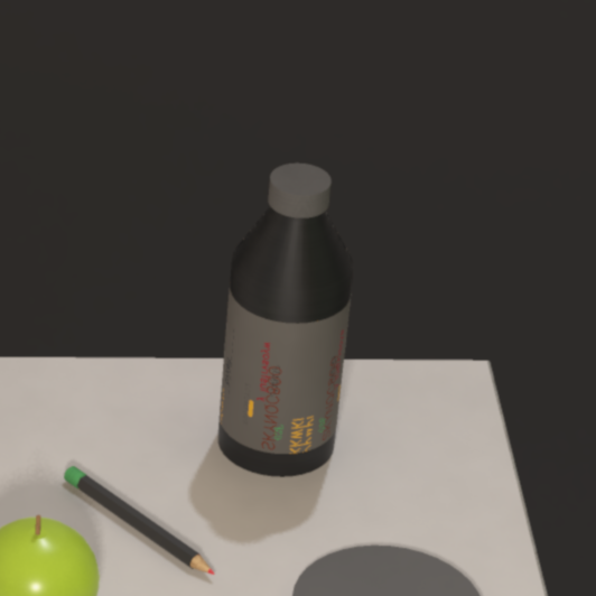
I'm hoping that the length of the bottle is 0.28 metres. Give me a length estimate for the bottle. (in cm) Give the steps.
Distance ≈ 159.2 cm
Endpoints: (270, 475), (303, 164)
Size in pixels = √((303 - 270)² + (475 - 164)²) = 313 px
Focal length ≈ 3160 px
Actual size = distance · size in pixels / focal length = 159.2 · 313 / 3160 = 15.8 cm
